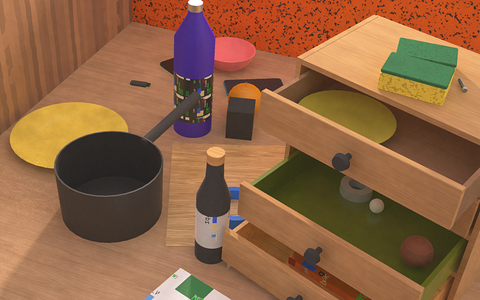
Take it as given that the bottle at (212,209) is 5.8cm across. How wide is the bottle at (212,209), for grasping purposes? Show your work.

True size ≈ 5.8 cm, as given
There's nothing to calculate: the width is 5.8 cm.
